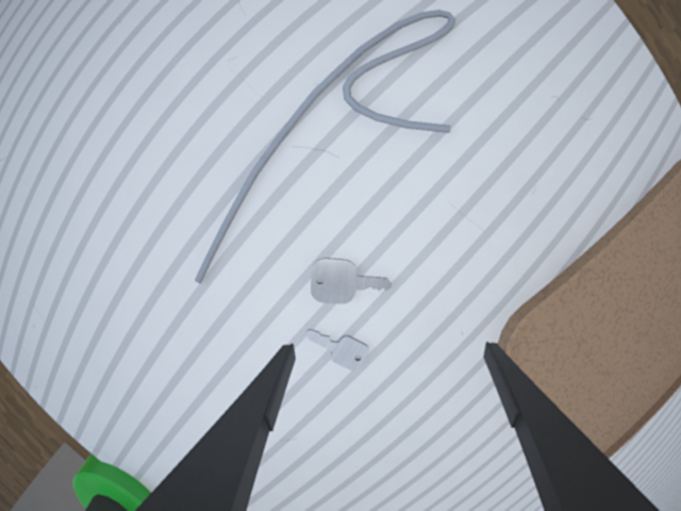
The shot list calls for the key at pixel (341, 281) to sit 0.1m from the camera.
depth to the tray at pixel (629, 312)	0.21m
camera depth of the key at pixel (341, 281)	0.19m
